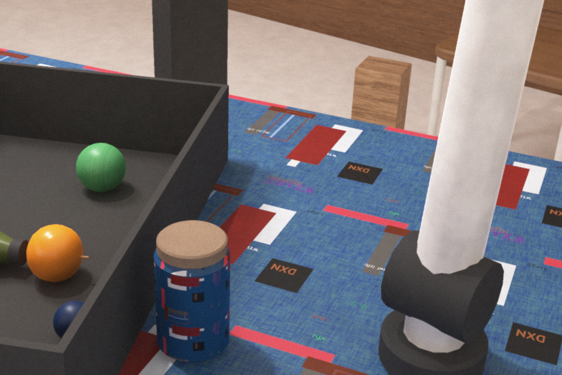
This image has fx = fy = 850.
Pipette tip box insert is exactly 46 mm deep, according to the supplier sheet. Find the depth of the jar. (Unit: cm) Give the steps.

Real size ≈ 14.3 cm
Edges: (192, 220), (192, 362)
Size in the image = 362 - 220 = 142 px
Depth = focal length · real size / size in the image = 850 · 14.3 / 142 = 85.6 cm
